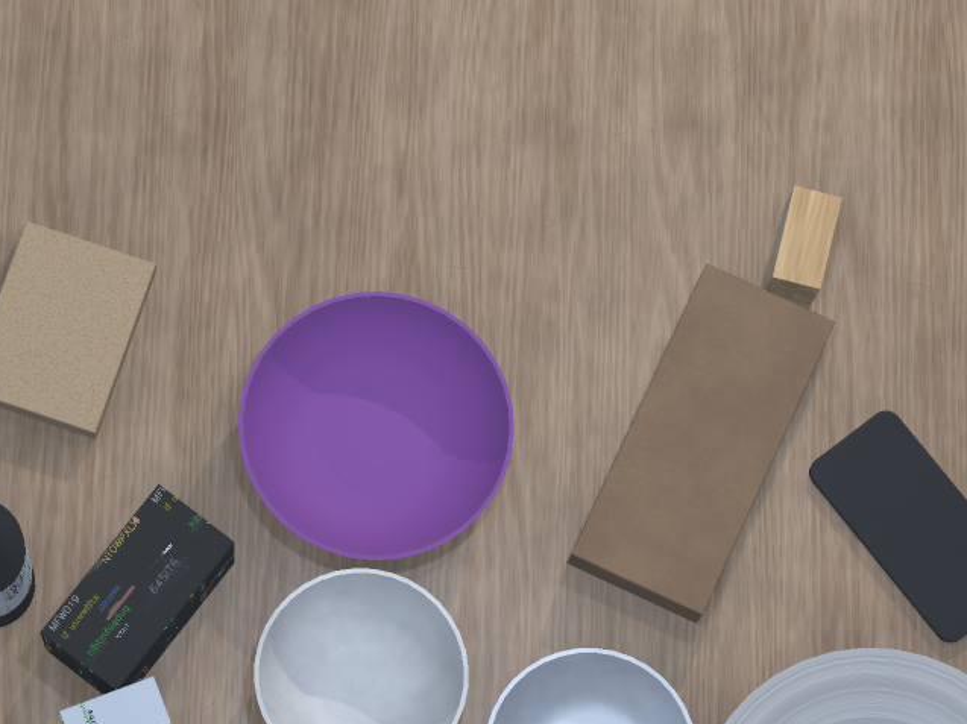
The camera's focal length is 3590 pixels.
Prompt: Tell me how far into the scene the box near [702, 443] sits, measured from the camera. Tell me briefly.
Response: 236 centimeters or so.

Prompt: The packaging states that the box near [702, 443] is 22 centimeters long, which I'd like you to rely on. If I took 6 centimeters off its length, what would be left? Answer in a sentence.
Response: It works out to 16 centimeters.

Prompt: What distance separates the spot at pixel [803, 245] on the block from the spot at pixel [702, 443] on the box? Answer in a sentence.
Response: I get 15 centimeters.

